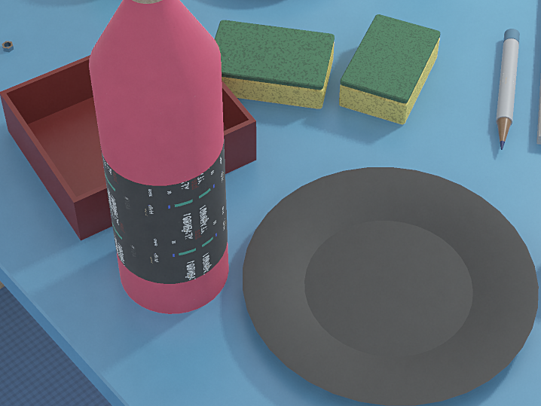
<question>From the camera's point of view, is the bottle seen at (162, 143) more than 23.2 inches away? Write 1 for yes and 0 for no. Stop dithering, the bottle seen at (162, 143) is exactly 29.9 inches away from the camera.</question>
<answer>1</answer>
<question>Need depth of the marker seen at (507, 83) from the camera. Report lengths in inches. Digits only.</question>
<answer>40.4</answer>
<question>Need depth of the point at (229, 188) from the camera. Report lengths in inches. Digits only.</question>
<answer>38.3</answer>
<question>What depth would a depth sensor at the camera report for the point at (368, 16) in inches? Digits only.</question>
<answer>43.2</answer>
